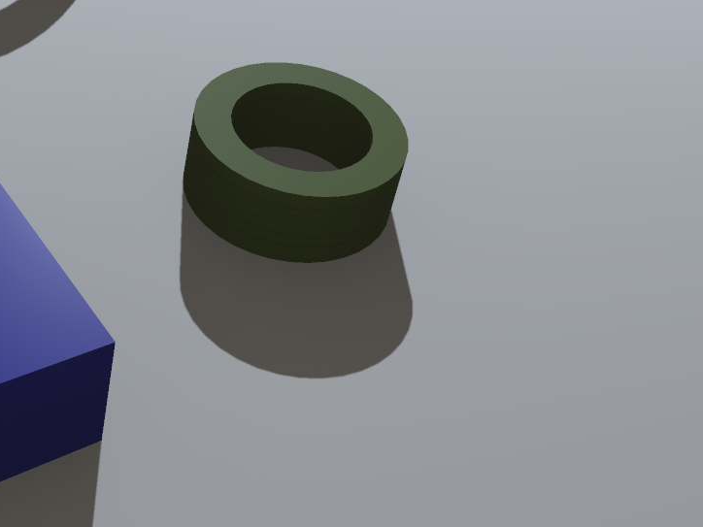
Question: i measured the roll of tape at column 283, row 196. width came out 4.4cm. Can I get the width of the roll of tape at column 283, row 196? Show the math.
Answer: True size ≈ 4.4 cm, as given
So the width is 4.4 cm.
